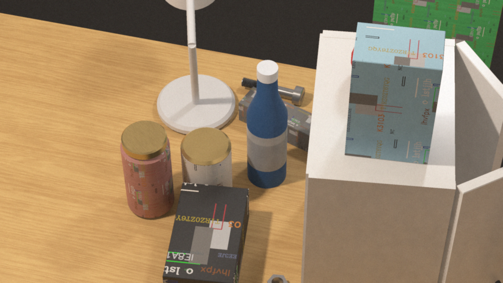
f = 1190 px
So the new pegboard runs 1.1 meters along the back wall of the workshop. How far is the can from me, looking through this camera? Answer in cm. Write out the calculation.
Physical span ≈ 7.3 cm
Edges: (181, 158), (231, 156)
Apparent span = √((231 - 181)² + (158 - 156)²) = 50 px
Depth = focal length · physical span / apparent span = 1190 · 7.3 / 50 = 173.7 cm
